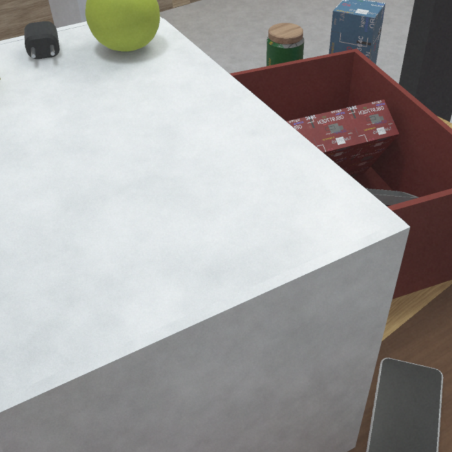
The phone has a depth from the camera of 655mm.
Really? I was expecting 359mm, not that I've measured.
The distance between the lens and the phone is 655mm.
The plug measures 33mm across.
